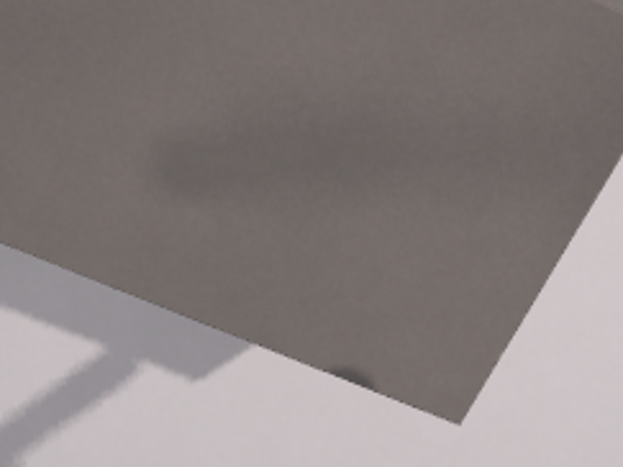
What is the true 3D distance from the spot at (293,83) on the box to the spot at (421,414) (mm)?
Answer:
roughly 164 mm
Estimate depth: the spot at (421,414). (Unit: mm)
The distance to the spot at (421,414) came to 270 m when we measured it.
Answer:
Roughly 268 mm. The 270 m figure must have the wrong number or unit.
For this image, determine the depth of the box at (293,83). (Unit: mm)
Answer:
roughly 131 mm
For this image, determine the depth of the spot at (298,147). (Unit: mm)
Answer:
roughly 135 mm
